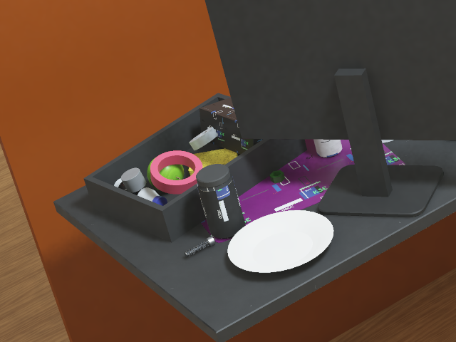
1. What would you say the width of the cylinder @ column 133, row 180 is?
Approx. 0.04 metres.
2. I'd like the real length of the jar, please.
Approx. 0.15 metres.
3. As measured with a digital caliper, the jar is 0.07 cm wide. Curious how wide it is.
I think there's been a mix-up: it looks like 0.07 metres, not 0.07 cm.
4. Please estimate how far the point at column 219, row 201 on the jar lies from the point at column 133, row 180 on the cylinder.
Approx. 0.25 metres.
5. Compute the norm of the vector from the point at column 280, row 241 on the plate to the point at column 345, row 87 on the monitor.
Approx. 0.32 metres.
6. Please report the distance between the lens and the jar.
Approx. 3.19 metres.
